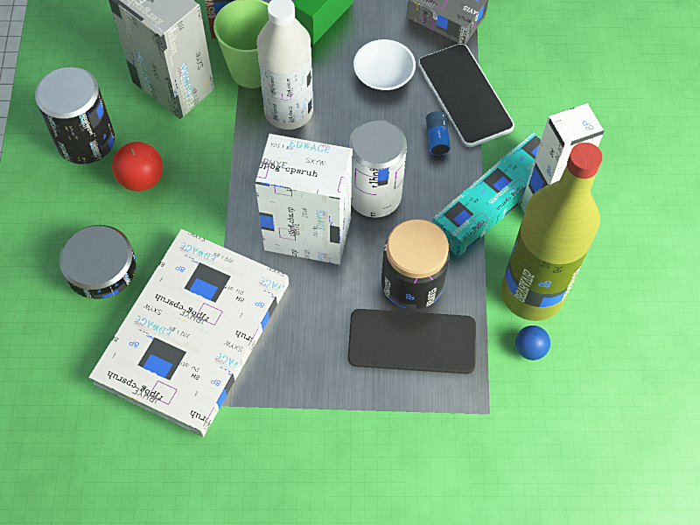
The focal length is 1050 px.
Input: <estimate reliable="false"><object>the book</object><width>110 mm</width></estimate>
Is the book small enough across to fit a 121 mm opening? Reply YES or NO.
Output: NO
